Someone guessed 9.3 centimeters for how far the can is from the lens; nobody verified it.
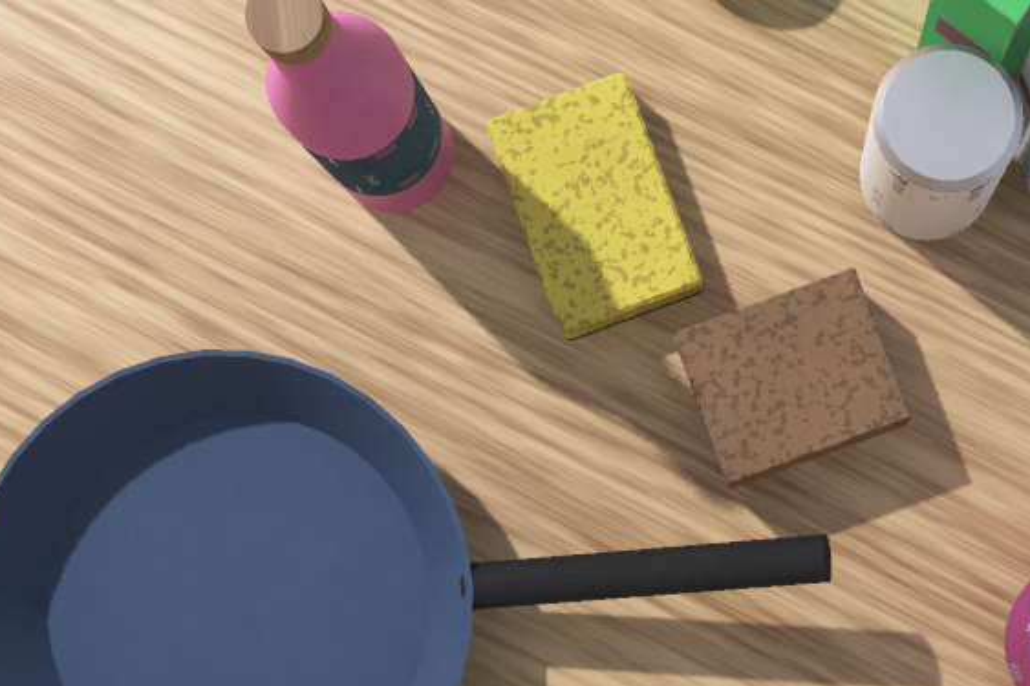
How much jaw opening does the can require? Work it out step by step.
Depth ≈ 87.3 cm
Opposite edges: (872, 109), (1002, 174)
Span in the image = √((1002 − 872)² + (174 − 109)²) = 145 px
Focal length ≈ 2000 px
Physical span = depth × span in the image ÷ focal length = 87.3 × 145 ÷ 2000 = 6.3 cm
